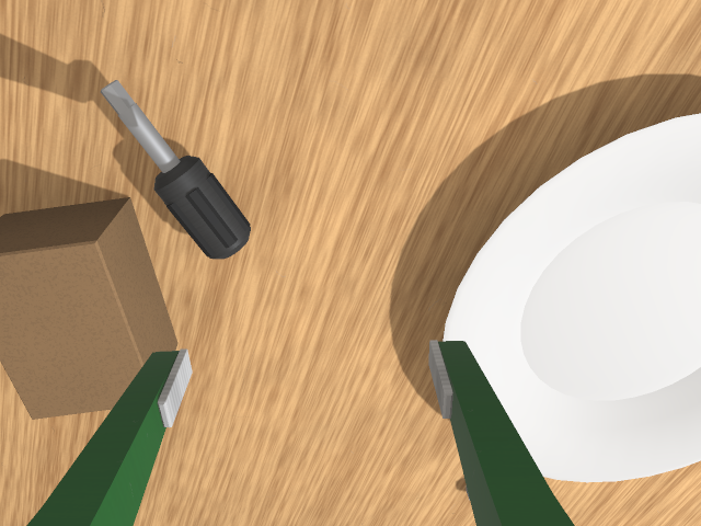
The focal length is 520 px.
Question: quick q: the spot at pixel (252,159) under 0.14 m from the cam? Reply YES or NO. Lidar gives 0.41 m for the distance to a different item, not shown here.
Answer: NO

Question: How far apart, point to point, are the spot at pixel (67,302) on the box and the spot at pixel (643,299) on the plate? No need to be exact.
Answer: 0.26 m

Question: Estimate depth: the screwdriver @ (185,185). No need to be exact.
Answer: 0.19 m

